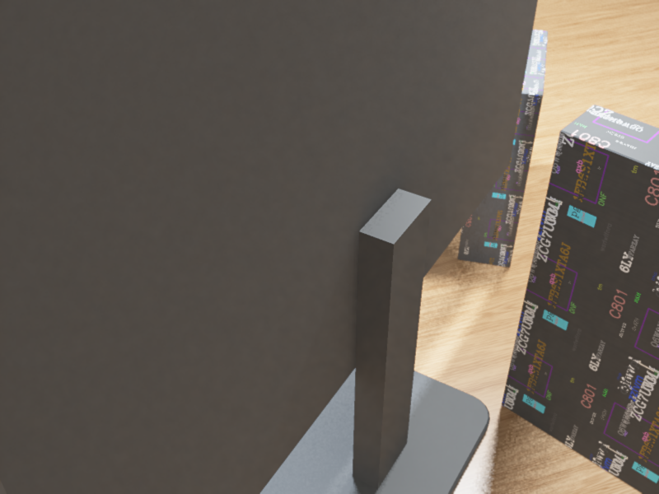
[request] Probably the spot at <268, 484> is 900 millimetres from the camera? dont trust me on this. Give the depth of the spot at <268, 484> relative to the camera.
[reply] 671 millimetres
